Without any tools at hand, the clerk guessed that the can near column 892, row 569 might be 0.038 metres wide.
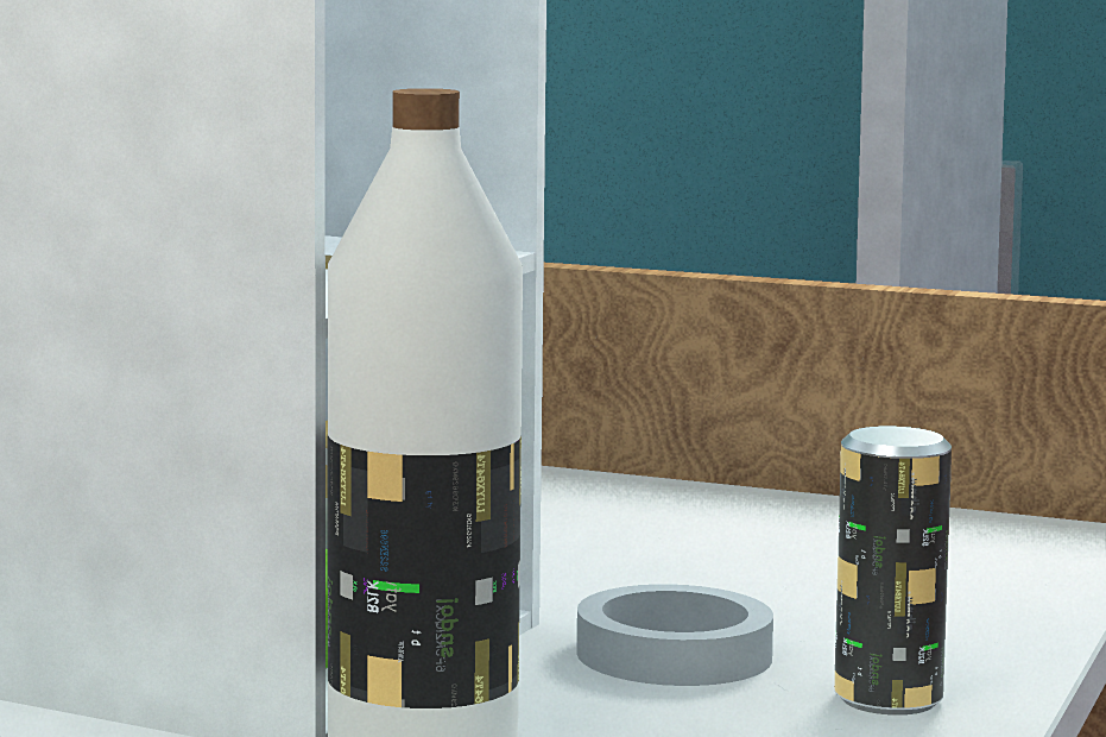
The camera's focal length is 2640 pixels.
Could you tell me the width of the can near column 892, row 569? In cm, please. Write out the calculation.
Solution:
Depth ≈ 128.4 cm
Edges: (838, 569), (947, 572)
Span in pixels = √((947 - 838)² + (572 - 569)²) = 109 px
Real span = depth × span in pixels / focal length = 128.4 × 109 / 2640 = 5.3 cm
